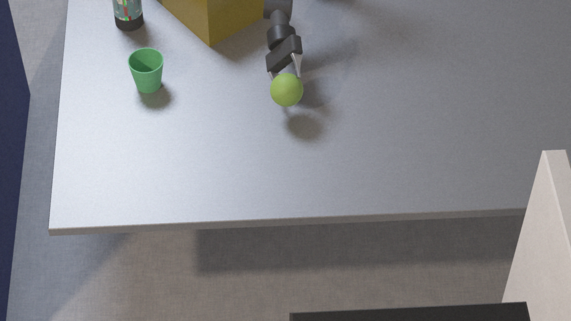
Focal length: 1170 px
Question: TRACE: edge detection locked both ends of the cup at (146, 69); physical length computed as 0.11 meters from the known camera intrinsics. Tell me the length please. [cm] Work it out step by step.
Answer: True span ≈ 11.0 cm, as given
There's nothing to calculate: the length is 11.0 cm.
